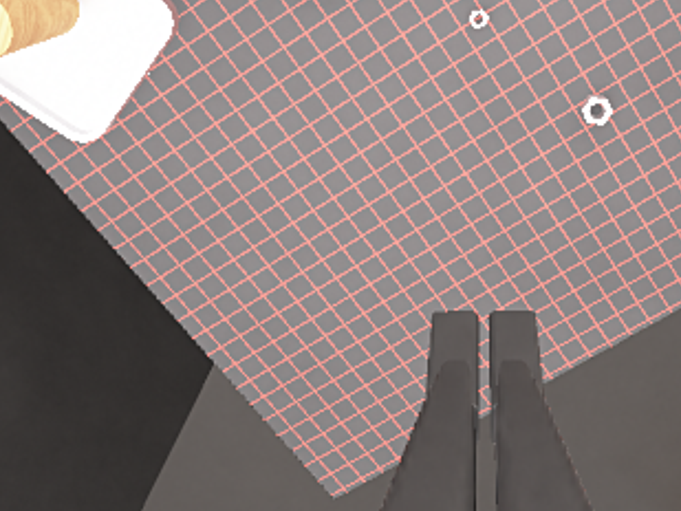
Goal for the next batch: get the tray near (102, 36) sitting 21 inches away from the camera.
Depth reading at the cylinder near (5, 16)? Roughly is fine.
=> 15 inches
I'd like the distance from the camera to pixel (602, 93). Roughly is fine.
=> 17 inches
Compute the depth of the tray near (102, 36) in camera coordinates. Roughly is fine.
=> 17 inches
